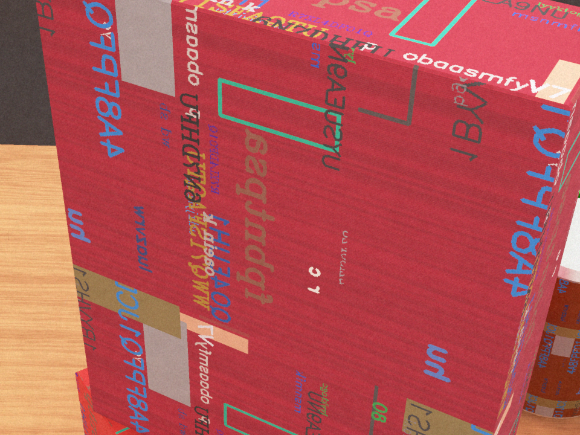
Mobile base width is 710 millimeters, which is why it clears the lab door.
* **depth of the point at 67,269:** 646 millimeters
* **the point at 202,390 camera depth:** 375 millimeters
